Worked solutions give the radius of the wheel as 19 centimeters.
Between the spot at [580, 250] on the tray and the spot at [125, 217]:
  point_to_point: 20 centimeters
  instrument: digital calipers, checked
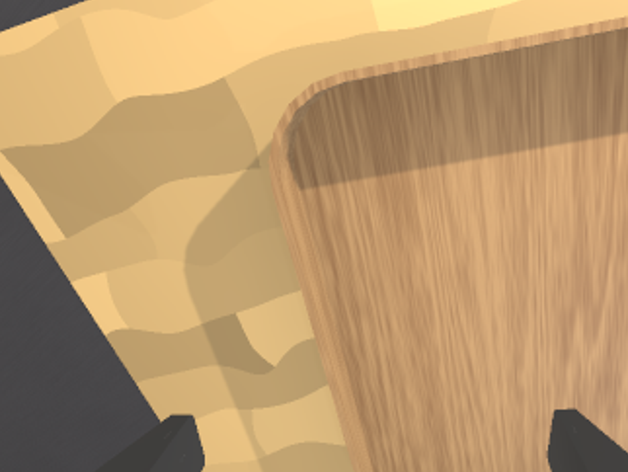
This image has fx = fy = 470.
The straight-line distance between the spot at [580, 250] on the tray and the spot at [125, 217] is 20 centimeters.
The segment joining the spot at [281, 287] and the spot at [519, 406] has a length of 13.6 centimeters.
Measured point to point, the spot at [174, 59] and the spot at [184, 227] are 6.6 centimeters apart.
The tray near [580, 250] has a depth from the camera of 19.2 centimeters.
